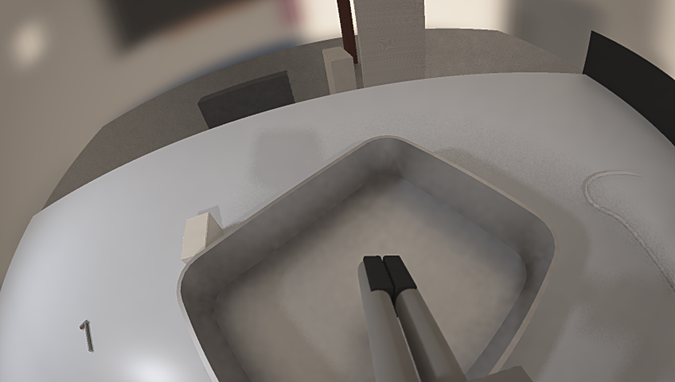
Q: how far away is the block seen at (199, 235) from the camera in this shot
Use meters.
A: ~0.183 m
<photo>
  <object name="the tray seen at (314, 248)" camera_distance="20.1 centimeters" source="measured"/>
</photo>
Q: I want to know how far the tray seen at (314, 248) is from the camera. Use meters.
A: 0.201 m
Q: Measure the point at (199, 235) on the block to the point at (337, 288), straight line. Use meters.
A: ~0.124 m
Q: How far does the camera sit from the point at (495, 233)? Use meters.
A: ~0.177 m
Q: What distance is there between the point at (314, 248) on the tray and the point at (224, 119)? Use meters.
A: ~1.849 m
